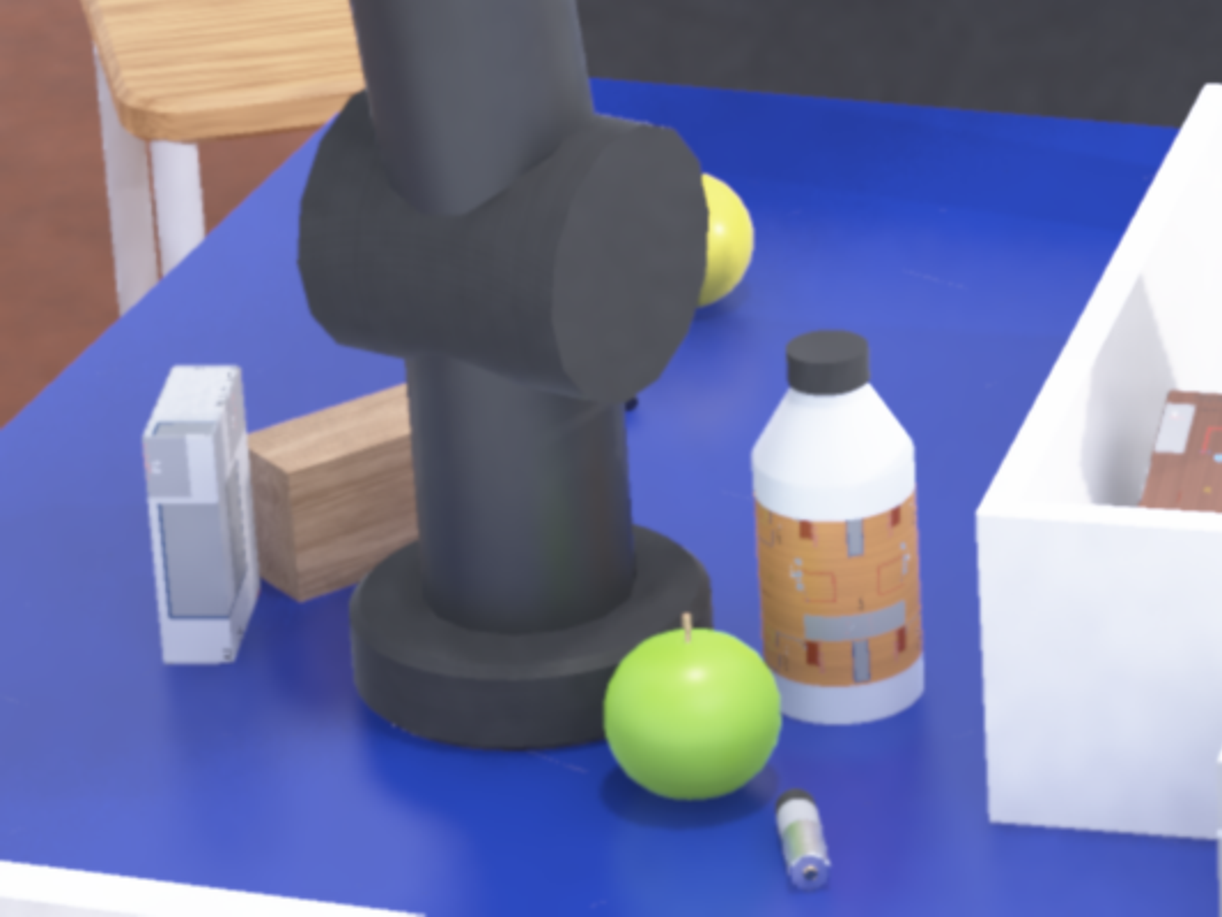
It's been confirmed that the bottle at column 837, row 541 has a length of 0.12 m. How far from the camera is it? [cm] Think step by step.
Actual size ≈ 12.0 cm (from the question)
Edge pixels: (826, 329), (846, 722)
Size in the image = √((846 − 826)² + (722 − 329)²) = 394 px
Focal length ≈ 6670 px
Distance = focal length × actual size / size in the image = 6670 × 12.0 / 394 = 203.1 cm
